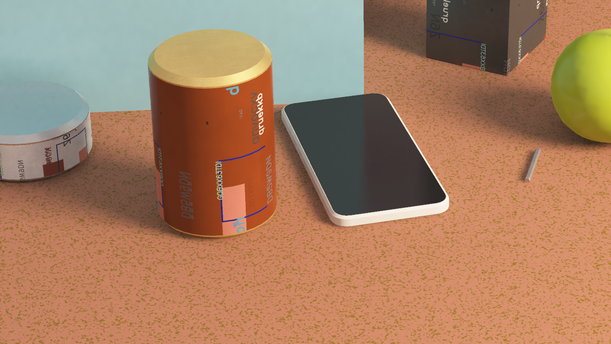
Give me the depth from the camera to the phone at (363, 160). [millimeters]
1121 mm
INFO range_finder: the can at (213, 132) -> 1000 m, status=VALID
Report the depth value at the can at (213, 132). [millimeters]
1000 m can't be right. It looks like about 1016 mm.
